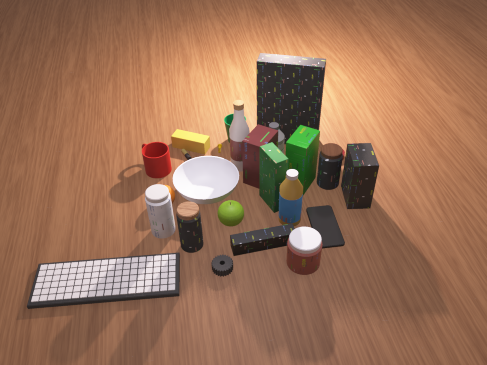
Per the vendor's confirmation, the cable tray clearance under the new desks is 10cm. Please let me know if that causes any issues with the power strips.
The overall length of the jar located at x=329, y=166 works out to 14cm.
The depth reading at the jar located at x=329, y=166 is 141cm.
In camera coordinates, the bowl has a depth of 152cm.
